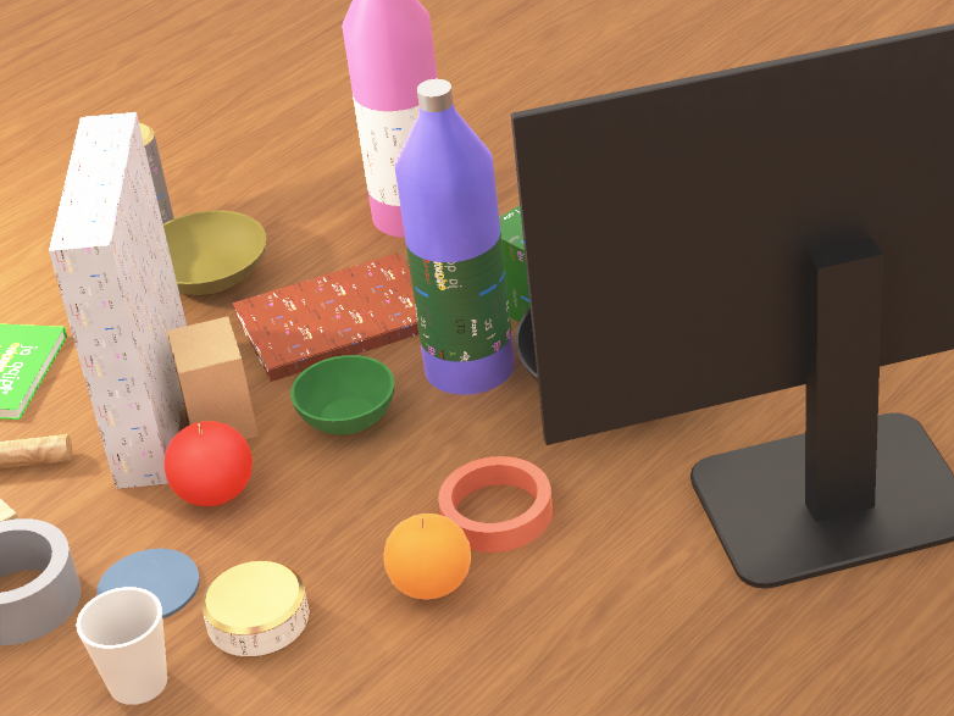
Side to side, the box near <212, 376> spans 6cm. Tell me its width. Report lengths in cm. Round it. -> 6cm
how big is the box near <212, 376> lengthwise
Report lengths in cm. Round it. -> 10cm.
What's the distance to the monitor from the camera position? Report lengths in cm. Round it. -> 168cm.
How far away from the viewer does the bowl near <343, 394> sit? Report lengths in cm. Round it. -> That's 203cm.
